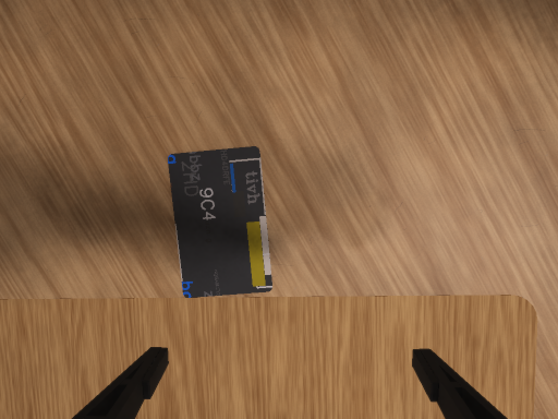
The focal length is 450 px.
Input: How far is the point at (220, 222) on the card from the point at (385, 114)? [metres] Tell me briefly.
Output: About 0.113 meters apart.
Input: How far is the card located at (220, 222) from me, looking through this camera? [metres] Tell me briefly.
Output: Roughly 0.263 meters.
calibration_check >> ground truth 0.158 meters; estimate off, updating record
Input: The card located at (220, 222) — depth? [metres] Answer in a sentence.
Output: The answer is 0.158 meters.
